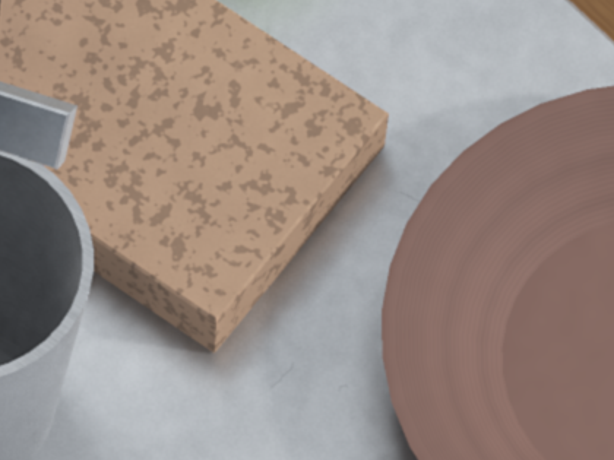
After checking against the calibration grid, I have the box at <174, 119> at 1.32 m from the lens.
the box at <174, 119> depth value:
1.32 m
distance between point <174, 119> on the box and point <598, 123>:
0.13 m
